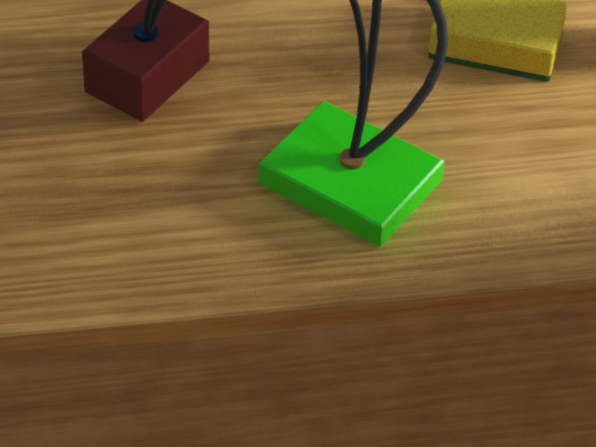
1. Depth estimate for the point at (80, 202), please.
1.85 m
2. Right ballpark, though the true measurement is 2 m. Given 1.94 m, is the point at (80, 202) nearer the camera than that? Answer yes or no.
No
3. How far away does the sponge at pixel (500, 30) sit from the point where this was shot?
2.12 m
